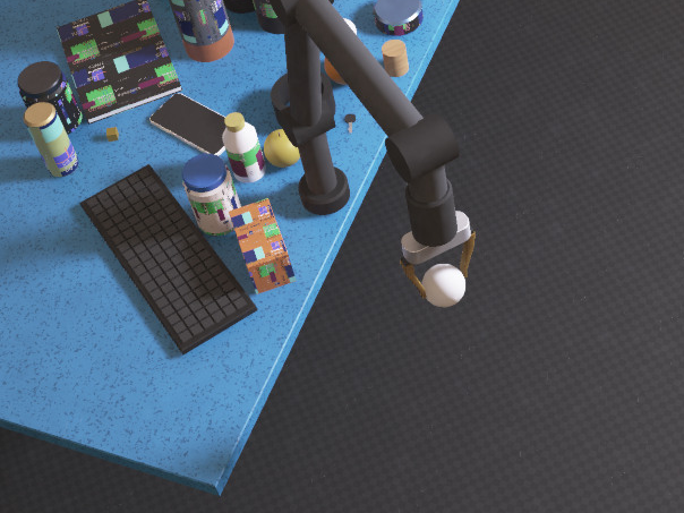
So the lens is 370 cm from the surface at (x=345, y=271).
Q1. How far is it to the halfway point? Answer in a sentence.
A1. That comes to 185 cm.

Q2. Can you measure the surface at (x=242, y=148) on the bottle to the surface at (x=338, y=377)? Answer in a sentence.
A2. In the real scene, the surface at (x=242, y=148) on the bottle and the surface at (x=338, y=377) are separated by 99 cm, point to point.

